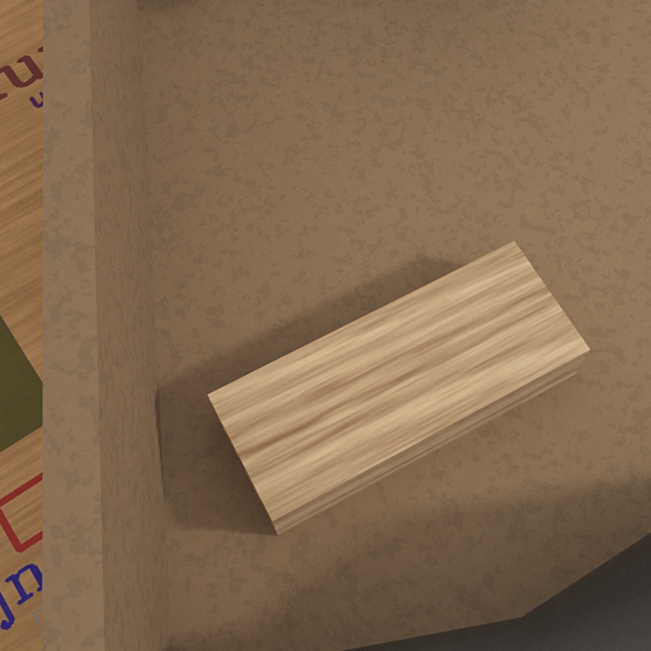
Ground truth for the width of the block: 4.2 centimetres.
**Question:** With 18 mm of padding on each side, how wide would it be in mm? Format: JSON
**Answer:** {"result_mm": 78}

